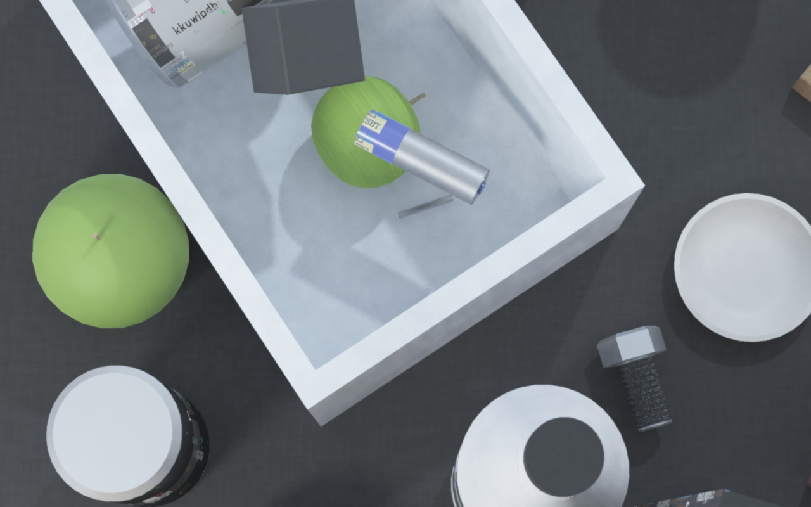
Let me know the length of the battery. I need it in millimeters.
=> 71 mm
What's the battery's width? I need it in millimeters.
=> 21 mm
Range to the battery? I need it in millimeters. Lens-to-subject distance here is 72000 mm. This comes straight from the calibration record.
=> About 903 mm, going by the photo. Is 72000 mm a typo?
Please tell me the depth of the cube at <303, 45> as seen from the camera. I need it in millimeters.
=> 869 mm
